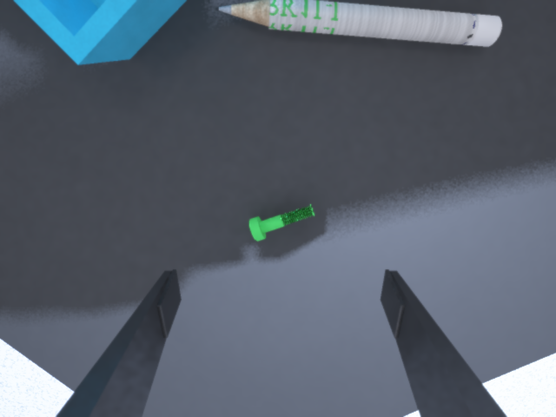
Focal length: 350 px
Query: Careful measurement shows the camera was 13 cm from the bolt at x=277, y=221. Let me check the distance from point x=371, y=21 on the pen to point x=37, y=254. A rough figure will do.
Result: 15 cm
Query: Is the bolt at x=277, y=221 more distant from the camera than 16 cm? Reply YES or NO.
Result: NO
